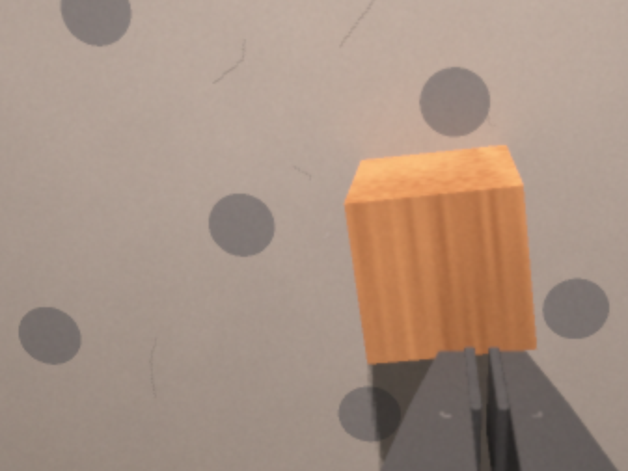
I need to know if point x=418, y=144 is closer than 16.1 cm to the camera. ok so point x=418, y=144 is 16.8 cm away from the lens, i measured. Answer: No
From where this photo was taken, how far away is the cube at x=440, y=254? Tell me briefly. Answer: The camera is 14 cm from the cube at x=440, y=254.
